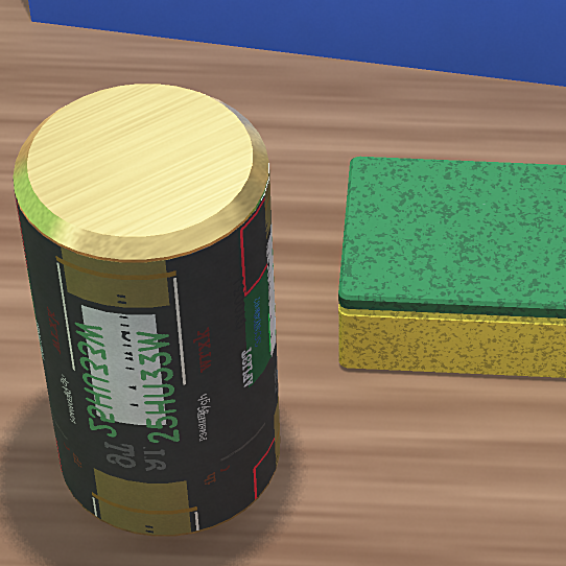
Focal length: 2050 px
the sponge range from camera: 0.62 meters
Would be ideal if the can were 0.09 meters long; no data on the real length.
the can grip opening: 0.06 meters
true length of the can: 0.13 meters
